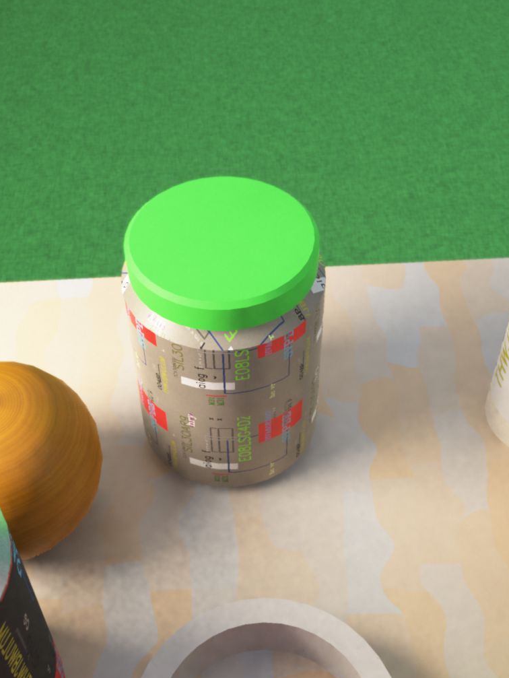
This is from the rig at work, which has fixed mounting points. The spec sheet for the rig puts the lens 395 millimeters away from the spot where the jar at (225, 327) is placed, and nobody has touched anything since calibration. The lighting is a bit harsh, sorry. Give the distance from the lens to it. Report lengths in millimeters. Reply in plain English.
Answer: The jar at (225, 327) is at a depth of 395 millimeters.
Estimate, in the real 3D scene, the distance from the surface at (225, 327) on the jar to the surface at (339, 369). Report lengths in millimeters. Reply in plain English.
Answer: A straight line from the surface at (225, 327) on the jar to the surface at (339, 369) would be 159 millimeters long.
